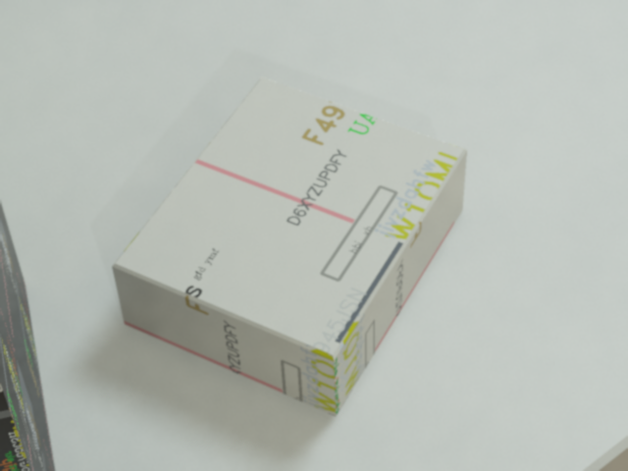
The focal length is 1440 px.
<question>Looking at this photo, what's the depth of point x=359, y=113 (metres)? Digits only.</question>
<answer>0.425</answer>
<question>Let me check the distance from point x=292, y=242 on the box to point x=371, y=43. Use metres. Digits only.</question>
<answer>0.116</answer>
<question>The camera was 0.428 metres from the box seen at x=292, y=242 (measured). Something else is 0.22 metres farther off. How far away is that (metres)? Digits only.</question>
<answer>0.648</answer>
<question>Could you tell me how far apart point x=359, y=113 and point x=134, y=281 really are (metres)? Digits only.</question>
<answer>0.093</answer>
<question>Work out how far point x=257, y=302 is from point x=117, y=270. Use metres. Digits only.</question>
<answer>0.044</answer>
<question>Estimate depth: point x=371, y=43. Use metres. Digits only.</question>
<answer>0.528</answer>
